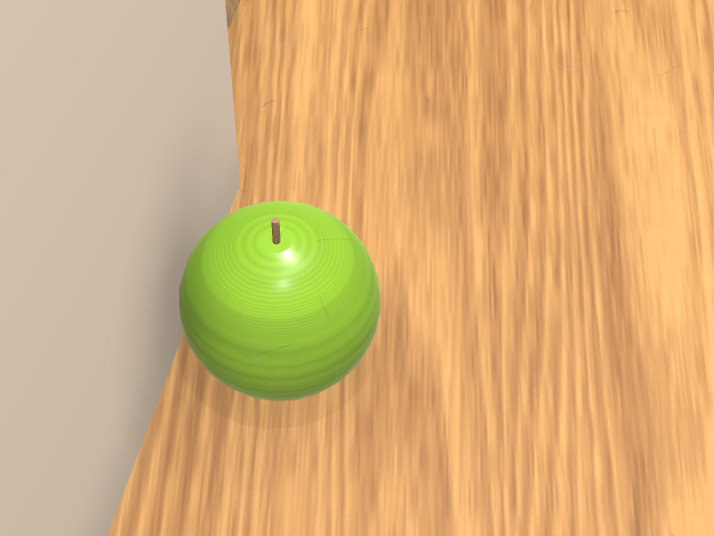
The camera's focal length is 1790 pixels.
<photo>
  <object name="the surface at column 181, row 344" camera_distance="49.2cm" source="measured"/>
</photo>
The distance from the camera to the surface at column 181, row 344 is 49.2cm.
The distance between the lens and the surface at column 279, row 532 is 45.5cm.
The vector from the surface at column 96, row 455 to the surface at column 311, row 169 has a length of 13.5cm.
